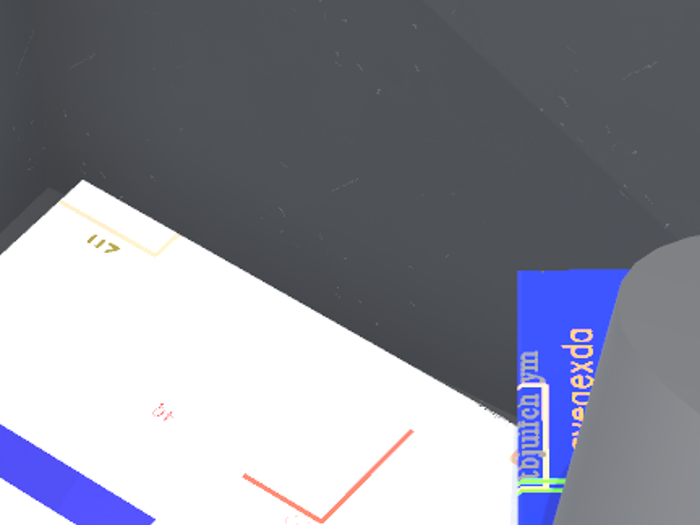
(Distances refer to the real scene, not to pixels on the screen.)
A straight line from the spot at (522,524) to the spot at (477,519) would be 17mm long.
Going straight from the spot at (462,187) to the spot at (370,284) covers 49mm.
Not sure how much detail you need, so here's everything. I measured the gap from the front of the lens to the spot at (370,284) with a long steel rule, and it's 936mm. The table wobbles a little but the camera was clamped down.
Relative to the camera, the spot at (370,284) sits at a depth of 936mm.
